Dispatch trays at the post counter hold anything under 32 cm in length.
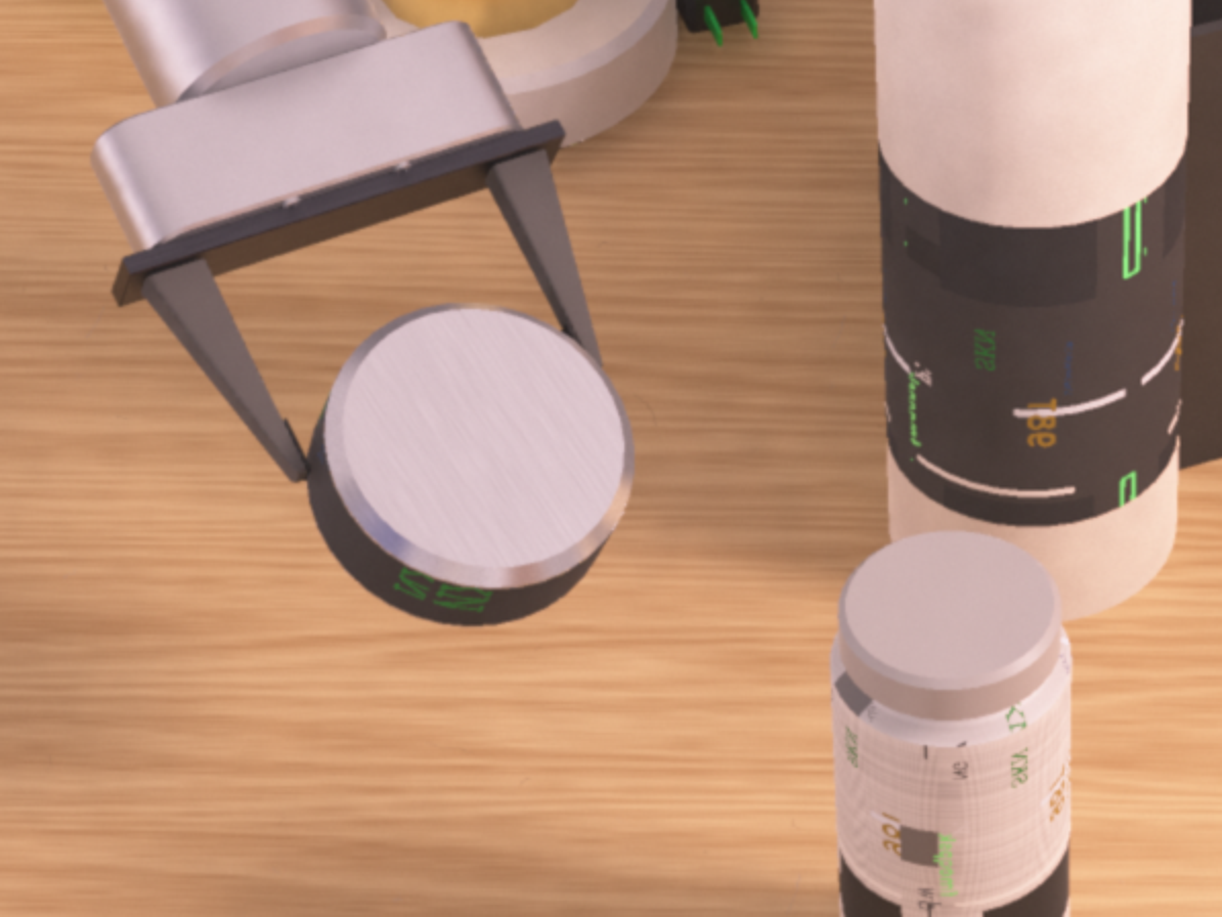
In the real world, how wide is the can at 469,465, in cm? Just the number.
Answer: 8.4
